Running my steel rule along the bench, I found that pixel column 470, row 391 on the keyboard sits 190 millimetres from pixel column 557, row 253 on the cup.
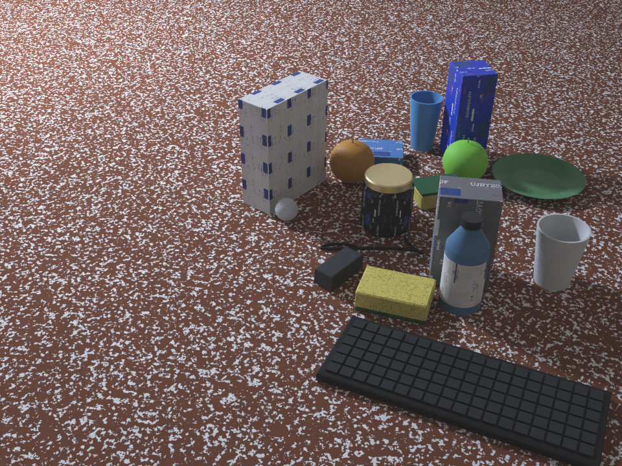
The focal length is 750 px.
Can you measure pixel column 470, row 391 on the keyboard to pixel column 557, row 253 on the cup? You said it's 190 millimetres.
